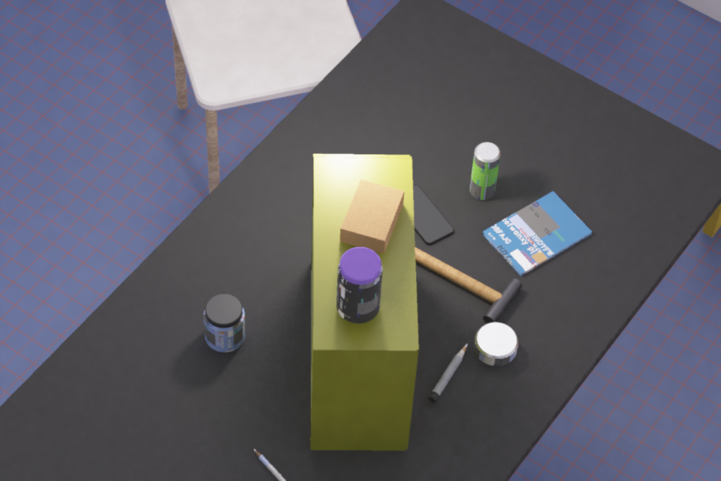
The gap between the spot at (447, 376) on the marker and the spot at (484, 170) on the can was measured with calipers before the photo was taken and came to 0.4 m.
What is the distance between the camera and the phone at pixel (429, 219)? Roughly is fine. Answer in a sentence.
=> Measured from the camera, the phone at pixel (429, 219) is 3.3 m away.
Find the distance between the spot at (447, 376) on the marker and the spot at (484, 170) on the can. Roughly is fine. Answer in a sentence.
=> Measured point to point, the spot at (447, 376) on the marker and the spot at (484, 170) on the can are 0.4 m apart.
